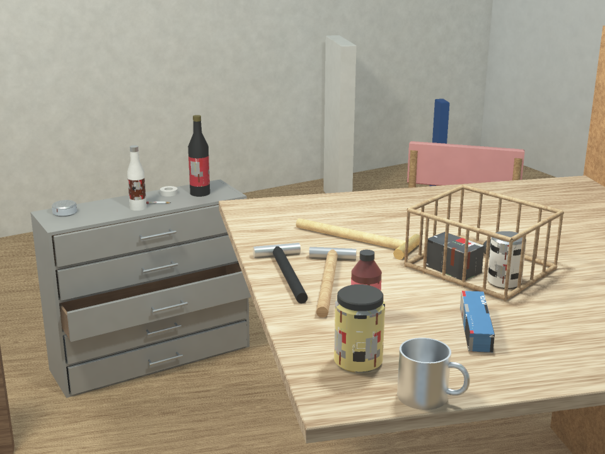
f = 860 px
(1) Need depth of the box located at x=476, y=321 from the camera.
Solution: 5.4 ft
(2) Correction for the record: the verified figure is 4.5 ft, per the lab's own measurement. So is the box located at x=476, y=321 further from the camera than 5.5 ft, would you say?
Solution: No
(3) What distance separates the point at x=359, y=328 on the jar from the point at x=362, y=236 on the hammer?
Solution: 1.7 ft
